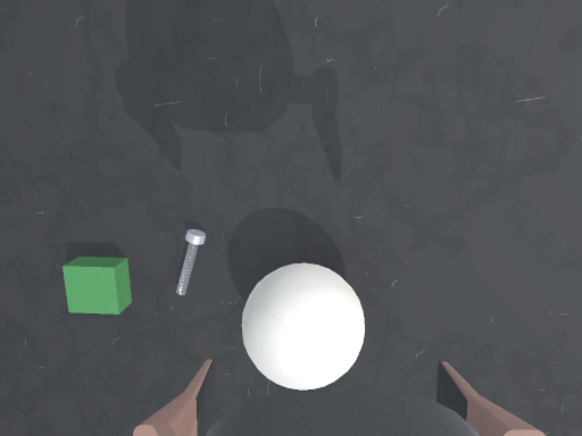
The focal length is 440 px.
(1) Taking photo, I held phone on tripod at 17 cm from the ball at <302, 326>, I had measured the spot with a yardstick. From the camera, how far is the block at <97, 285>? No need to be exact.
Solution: 22 cm
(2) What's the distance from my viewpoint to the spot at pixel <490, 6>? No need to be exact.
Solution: 18 cm
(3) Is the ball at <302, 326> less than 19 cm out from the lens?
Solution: yes
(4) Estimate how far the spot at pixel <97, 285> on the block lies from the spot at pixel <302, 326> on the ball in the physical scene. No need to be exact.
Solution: 11 cm
